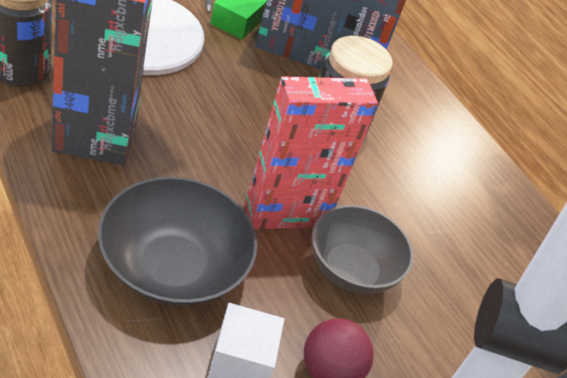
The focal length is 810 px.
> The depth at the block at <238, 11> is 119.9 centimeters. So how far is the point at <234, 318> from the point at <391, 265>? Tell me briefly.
23.6 centimeters
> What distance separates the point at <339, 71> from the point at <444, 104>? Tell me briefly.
25.4 centimeters
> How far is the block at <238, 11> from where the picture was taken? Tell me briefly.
119.9 centimeters.
